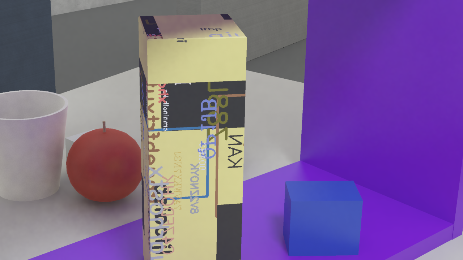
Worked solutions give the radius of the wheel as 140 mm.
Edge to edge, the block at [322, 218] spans 62 mm.
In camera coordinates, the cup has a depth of 762 mm.
